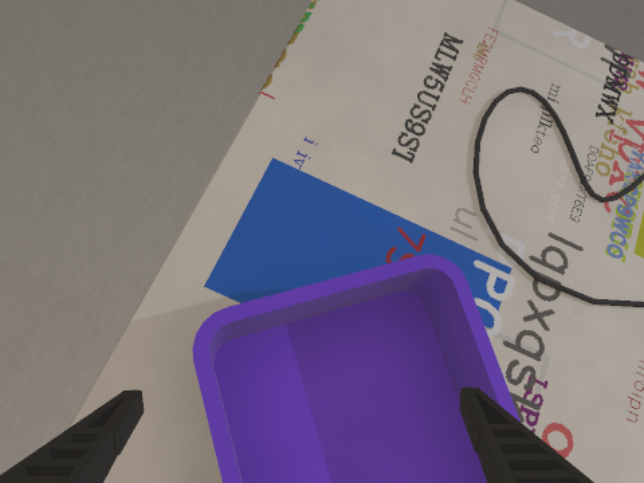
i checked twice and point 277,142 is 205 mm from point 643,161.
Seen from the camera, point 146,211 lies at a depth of 1010 mm.
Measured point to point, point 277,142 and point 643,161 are 205 mm apart.
